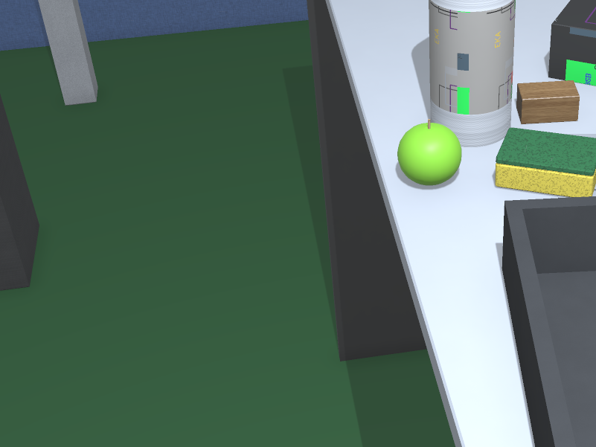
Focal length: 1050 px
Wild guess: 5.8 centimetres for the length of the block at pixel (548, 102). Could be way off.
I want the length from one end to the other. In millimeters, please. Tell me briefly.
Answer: Around 69 millimeters, longest side.
